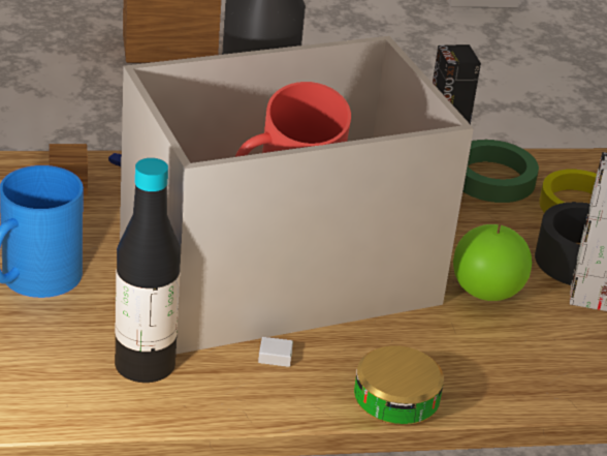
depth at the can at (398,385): 1.44 metres
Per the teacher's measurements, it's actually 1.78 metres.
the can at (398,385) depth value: 1.78 metres
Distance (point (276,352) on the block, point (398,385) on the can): 0.17 metres
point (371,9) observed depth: 4.63 metres
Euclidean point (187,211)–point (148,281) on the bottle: 0.09 metres
